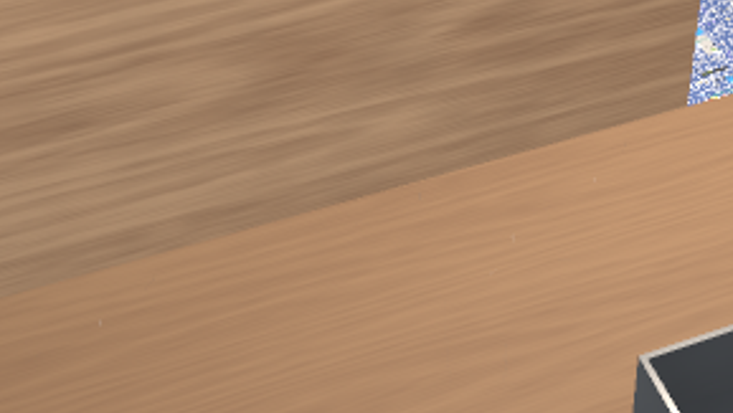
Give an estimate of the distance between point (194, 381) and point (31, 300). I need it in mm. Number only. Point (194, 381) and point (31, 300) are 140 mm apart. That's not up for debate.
140
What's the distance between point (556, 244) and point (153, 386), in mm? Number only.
270
